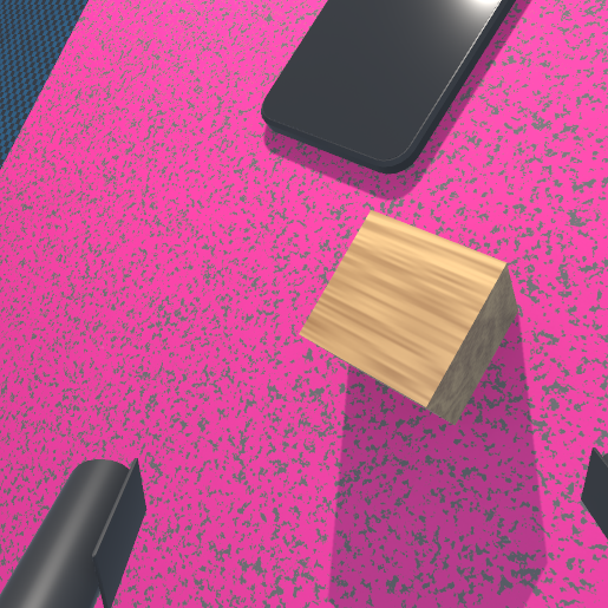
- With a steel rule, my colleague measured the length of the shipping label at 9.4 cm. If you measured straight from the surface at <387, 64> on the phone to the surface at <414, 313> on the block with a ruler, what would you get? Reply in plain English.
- Around 11.5 cm, point to point.
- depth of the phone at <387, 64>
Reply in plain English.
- The phone at <387, 64> sits about 20.4 cm away.
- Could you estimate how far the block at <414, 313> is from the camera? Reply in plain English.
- Its depth is about 13.6 cm.
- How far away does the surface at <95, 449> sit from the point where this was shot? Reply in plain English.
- That's 21.7 cm.
